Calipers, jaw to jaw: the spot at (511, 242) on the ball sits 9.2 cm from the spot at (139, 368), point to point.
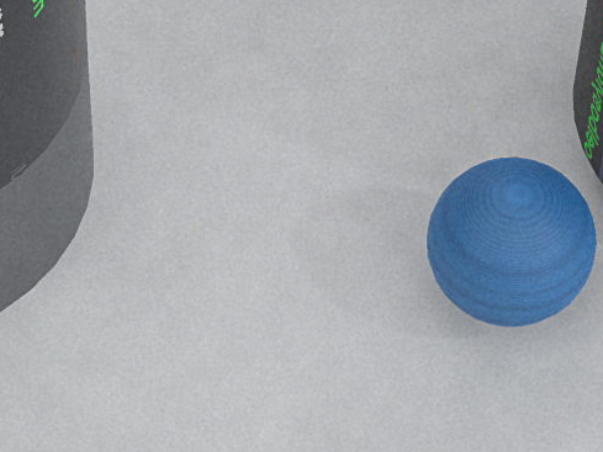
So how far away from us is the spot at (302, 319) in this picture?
That's 70.7 cm.

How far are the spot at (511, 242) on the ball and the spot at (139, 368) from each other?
It comes to 9.2 cm.

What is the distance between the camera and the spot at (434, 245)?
The depth is 68.9 cm.

